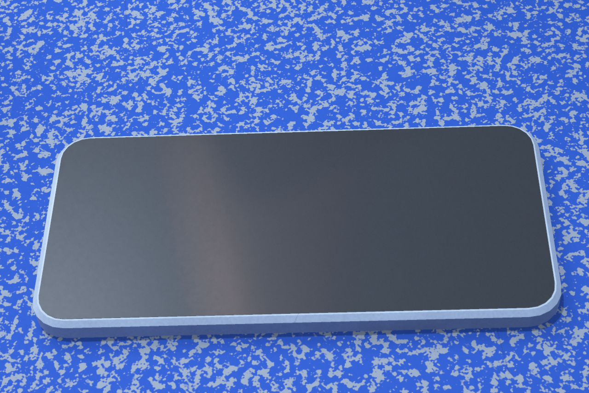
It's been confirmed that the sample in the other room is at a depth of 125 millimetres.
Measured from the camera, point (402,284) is 355 millimetres away.
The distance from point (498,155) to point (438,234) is 36 millimetres.
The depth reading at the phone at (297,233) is 368 millimetres.
